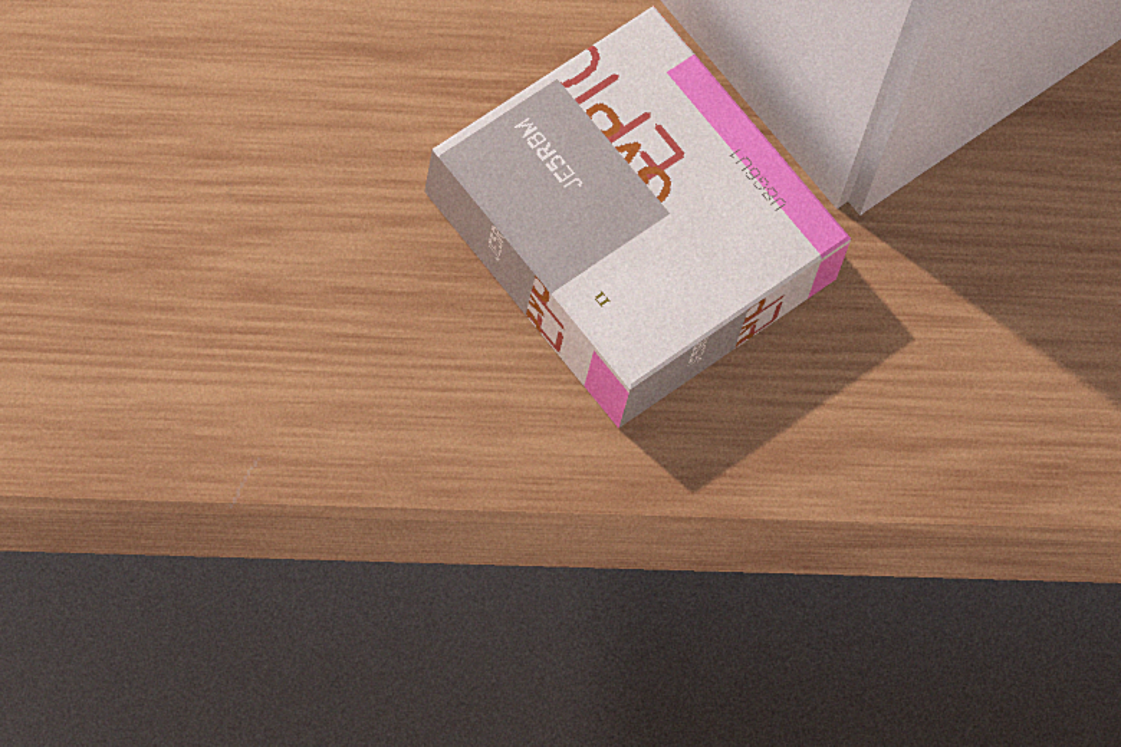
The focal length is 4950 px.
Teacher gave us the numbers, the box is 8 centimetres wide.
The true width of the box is 8 centimetres.
